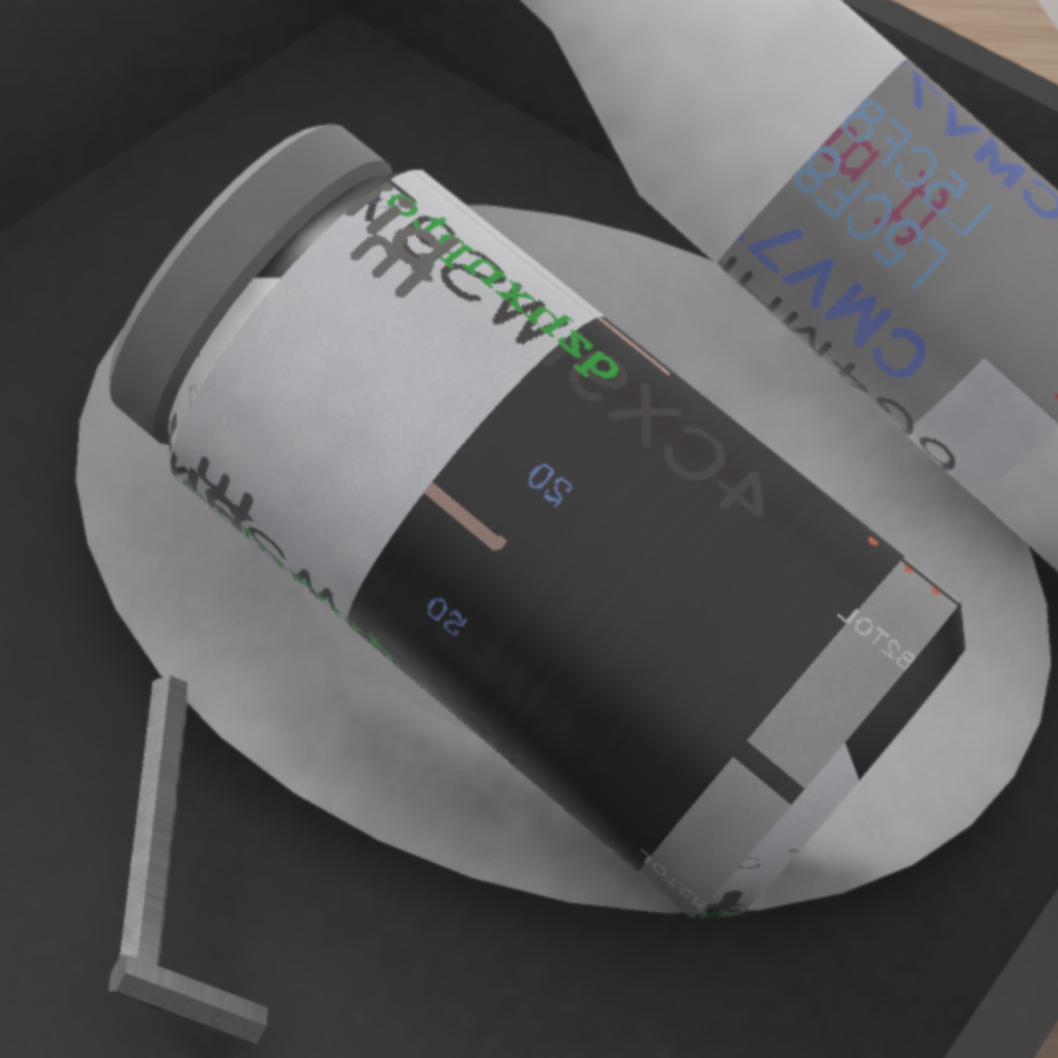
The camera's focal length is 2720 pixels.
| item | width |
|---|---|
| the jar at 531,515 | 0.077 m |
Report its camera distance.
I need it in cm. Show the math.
Real size ≈ 7.7 cm, as given
Edge pixels: (393, 663), (650, 354)
Size in the image = √((650 − 393)² + (663 − 354)²) = 402 px
Distance from the camera = focal length × real size ÷ size in the image = 2720 × 7.7 ÷ 402 = 52.1 cm
